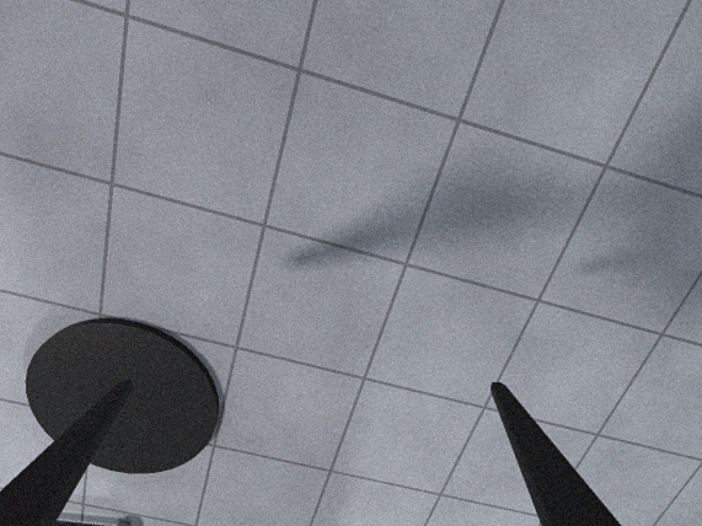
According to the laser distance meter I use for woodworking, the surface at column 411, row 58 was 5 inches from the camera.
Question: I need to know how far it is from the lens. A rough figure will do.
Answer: 5 inches

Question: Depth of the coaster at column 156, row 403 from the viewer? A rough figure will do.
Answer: 7 inches

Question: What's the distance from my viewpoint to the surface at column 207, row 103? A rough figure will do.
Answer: 5 inches

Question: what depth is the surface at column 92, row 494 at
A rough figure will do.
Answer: 7 inches

